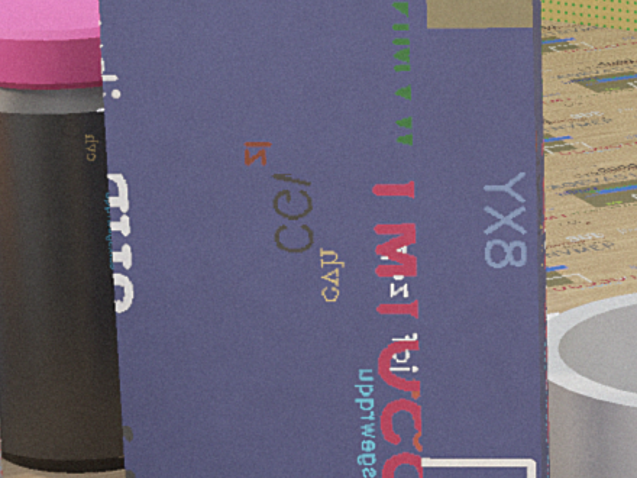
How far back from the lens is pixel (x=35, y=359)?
Its depth is about 76.8 cm.
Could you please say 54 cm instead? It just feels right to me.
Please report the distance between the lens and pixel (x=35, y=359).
Around 76.8 cm.
